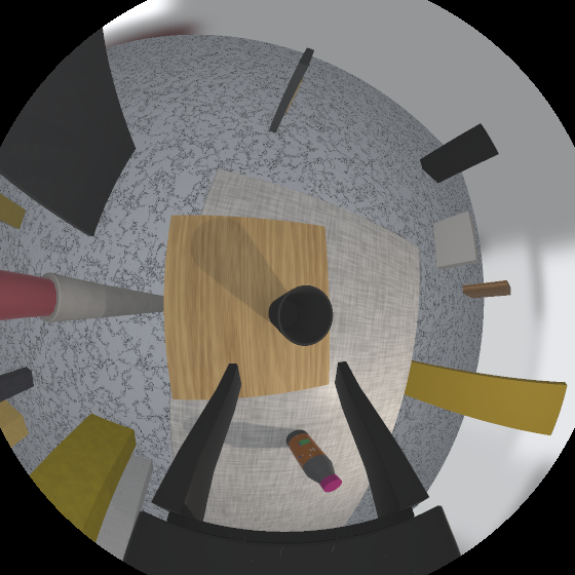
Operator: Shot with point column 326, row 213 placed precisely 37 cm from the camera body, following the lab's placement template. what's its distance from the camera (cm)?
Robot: 37 cm
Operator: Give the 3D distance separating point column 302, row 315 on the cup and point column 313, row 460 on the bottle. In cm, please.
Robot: roughly 23.9 cm
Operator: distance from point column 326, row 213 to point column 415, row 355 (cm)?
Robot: roughly 197.5 cm
